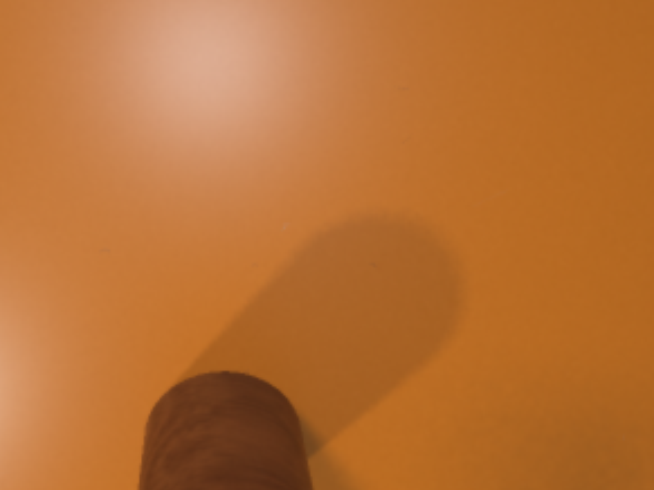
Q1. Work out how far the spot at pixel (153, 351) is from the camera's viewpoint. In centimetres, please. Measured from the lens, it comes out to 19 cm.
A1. 19 cm

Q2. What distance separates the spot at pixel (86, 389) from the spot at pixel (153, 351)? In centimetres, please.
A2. approximately 2.1 cm

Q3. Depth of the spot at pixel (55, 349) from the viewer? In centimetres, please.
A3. approximately 18.6 cm

